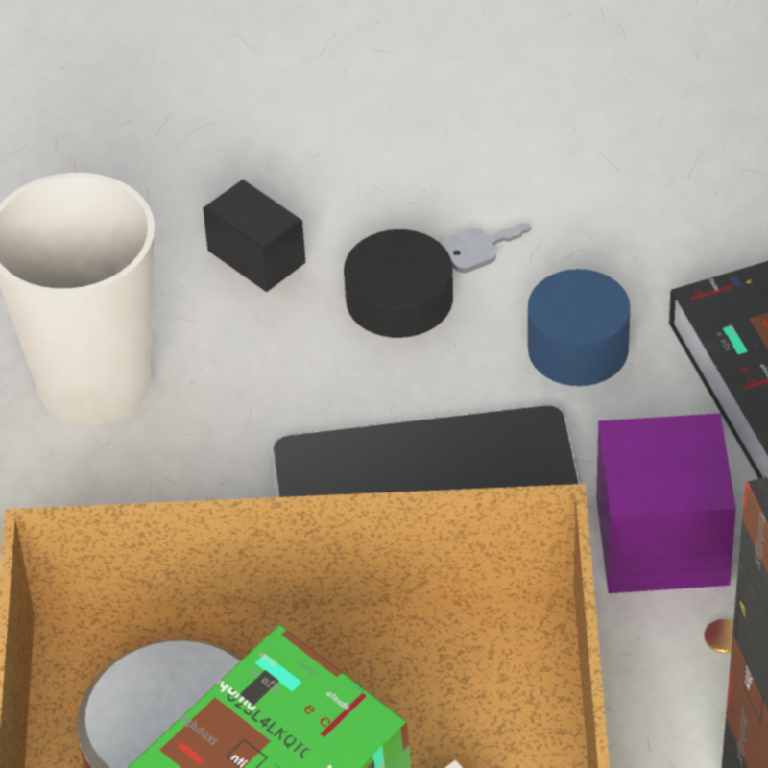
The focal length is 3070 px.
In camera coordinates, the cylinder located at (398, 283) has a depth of 1.54 m.
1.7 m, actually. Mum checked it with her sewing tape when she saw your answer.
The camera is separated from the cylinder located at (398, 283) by 1.7 m.
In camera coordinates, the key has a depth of 1.75 m.
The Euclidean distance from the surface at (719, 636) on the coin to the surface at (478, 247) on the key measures 0.3 m.
